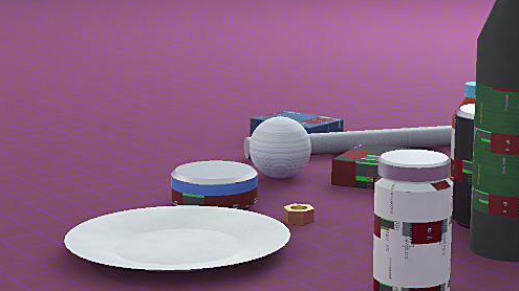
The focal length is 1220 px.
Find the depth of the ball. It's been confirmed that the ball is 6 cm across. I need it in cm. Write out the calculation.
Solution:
Physical size = 6.0 cm (as stated)
Opposite edges: (250, 148), (310, 148)
Size in pixels = 310 - 250 = 60 px
Distance from the camera = focal length * physical size / size in pixels = 1220 * 6.0 / 60 = 122.0 cm
